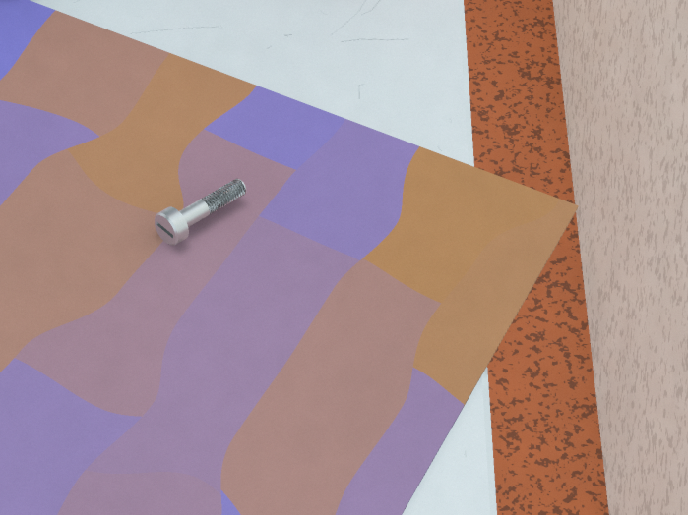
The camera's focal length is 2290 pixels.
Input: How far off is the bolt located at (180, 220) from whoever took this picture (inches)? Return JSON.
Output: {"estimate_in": 23.6}
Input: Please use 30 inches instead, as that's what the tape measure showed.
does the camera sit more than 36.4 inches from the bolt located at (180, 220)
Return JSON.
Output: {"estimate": false}
